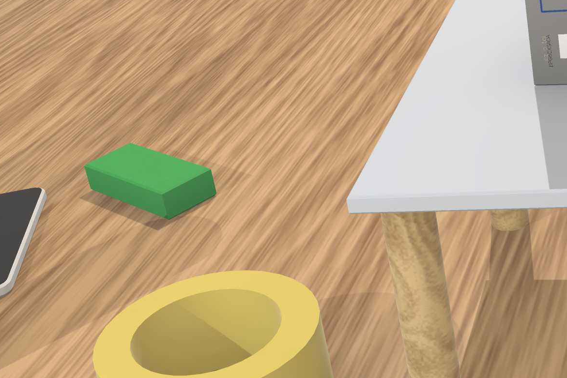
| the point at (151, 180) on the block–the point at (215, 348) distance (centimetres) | 23 |
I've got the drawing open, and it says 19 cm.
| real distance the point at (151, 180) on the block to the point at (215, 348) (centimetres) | 19 |
